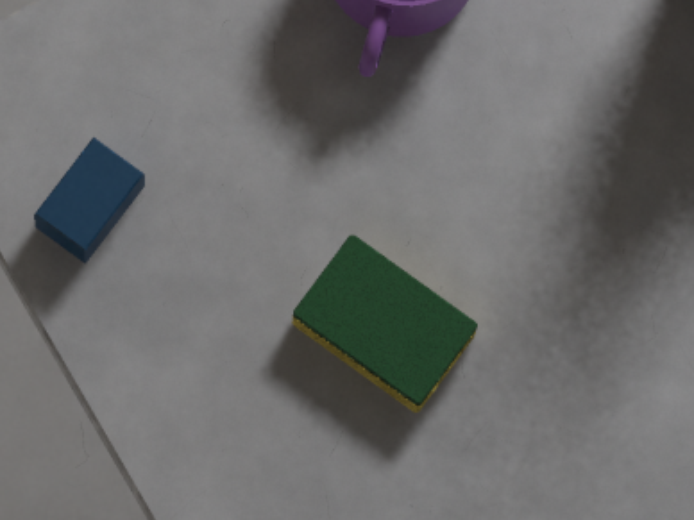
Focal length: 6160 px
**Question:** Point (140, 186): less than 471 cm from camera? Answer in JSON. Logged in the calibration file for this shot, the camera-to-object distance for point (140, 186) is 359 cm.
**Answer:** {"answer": true}

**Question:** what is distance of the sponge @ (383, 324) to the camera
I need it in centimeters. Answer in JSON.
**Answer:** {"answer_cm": 356}

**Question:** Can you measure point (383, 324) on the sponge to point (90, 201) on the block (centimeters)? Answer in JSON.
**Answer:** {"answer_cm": 18}

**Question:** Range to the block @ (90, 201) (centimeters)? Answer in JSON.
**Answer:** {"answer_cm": 356}

